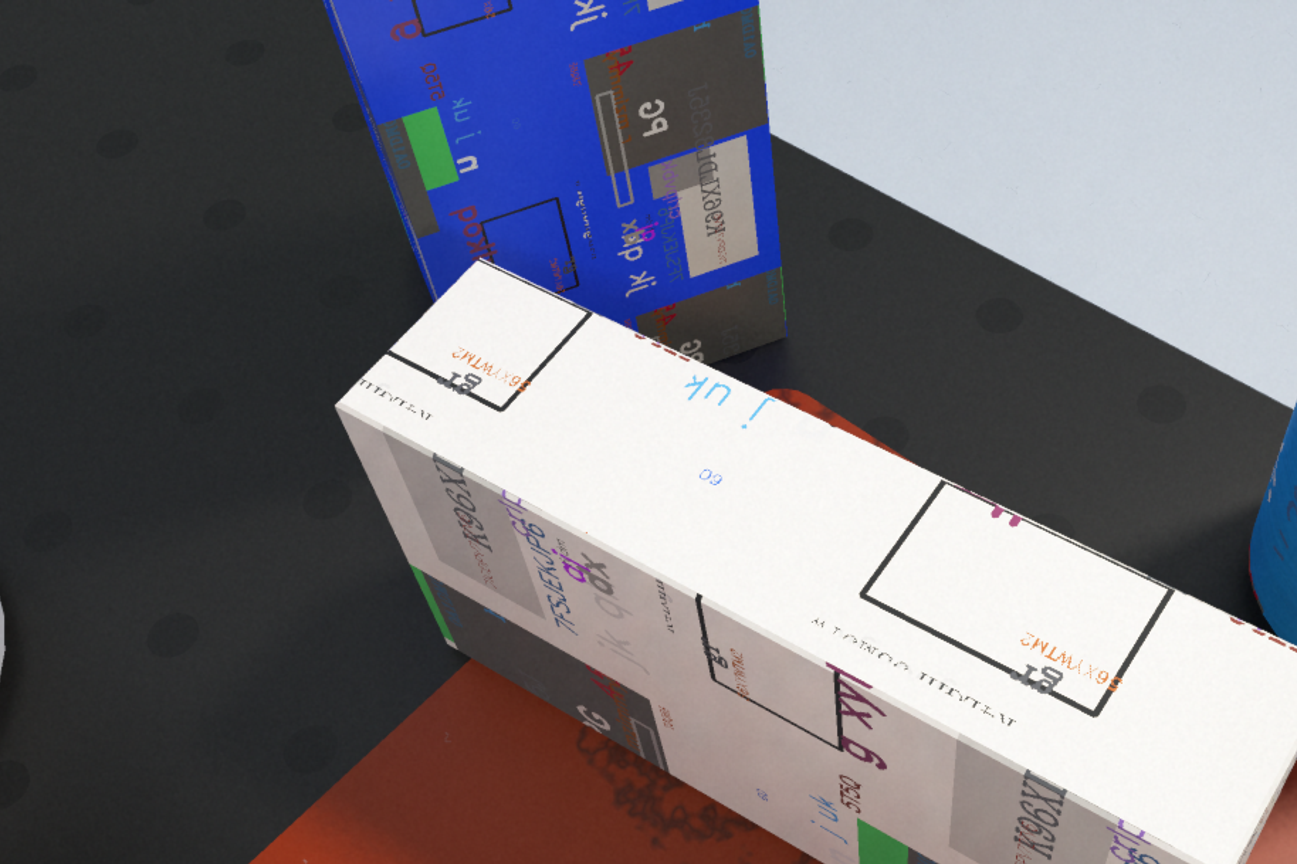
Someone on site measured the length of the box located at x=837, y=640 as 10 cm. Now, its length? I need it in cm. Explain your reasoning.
True size ≈ 10.0 cm, as given
There's nothing to calculate: the length is 10.0 cm.
